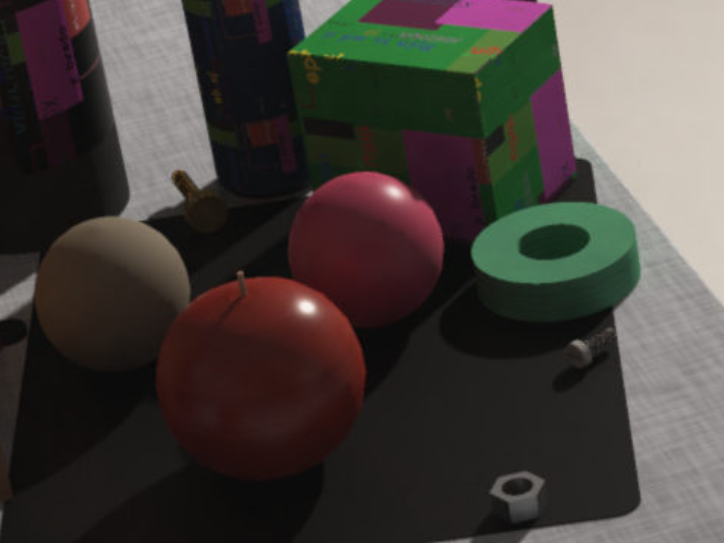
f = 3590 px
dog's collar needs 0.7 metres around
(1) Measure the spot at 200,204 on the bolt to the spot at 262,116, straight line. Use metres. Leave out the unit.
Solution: 0.05
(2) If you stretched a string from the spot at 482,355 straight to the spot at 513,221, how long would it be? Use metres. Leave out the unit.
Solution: 0.08
